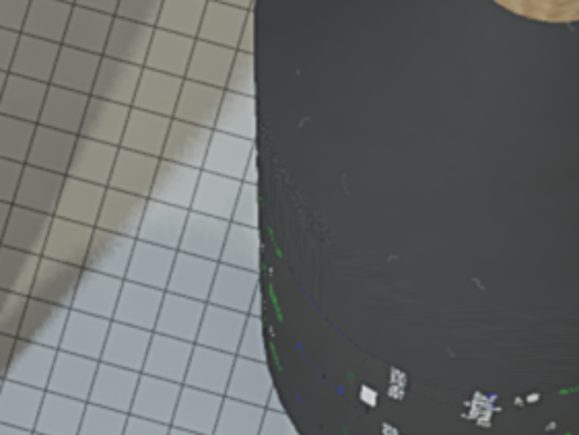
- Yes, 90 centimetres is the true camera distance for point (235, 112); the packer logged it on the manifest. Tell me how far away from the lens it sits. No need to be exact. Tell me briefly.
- Based on your figure, 90 centimetres.
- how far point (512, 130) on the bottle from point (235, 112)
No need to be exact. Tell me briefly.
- It comes to 28 centimetres.
